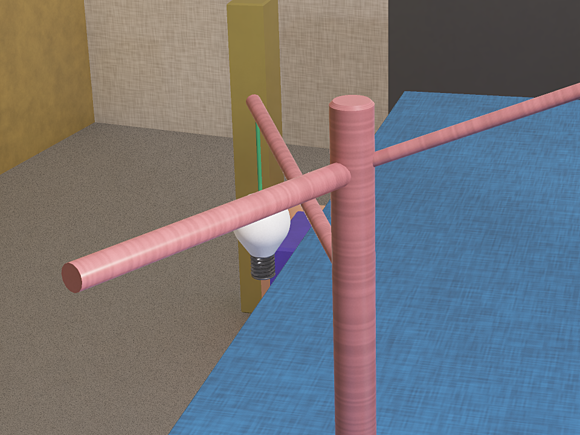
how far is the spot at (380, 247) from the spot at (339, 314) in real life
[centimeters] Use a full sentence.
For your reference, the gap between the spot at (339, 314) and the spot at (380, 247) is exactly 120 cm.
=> A string stretched from the spot at (339, 314) to the spot at (380, 247) would measure 120 cm.
